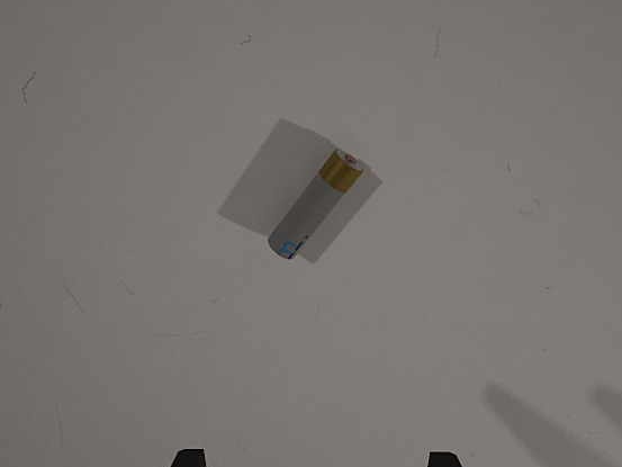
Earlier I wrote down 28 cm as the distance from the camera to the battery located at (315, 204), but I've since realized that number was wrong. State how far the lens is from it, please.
20.6 cm.
